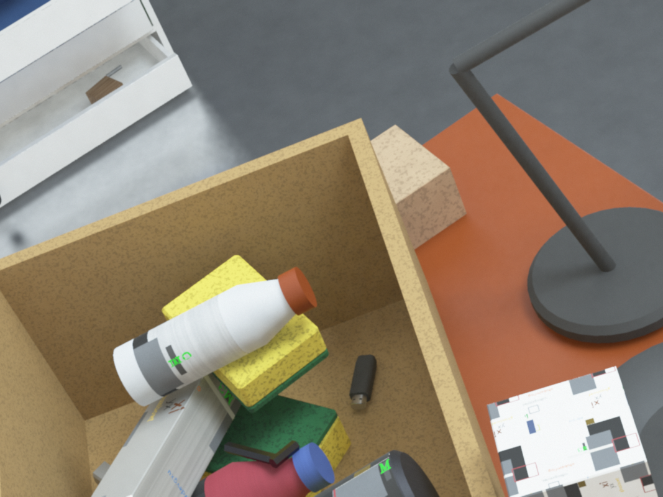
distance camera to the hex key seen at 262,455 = 1.086 m
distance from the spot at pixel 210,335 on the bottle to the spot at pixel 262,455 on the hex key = 0.086 m
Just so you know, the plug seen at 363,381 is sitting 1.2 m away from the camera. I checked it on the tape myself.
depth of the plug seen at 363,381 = 1.2 m
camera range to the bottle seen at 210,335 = 1.084 m
